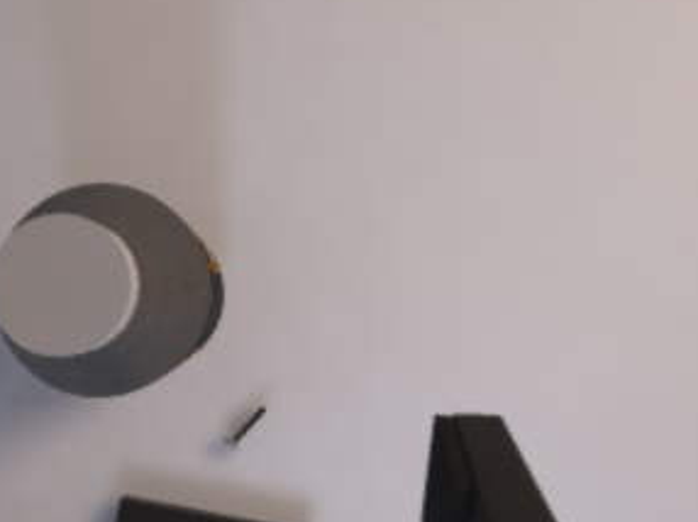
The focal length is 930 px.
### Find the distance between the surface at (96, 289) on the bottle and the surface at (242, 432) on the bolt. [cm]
16.9 cm

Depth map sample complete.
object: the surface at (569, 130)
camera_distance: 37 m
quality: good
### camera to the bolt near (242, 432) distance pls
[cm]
35 cm

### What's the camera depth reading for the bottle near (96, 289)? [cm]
19.1 cm

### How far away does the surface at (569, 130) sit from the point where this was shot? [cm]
That 37 m doesn't fit this picture. I'd estimate 37.2 cm.

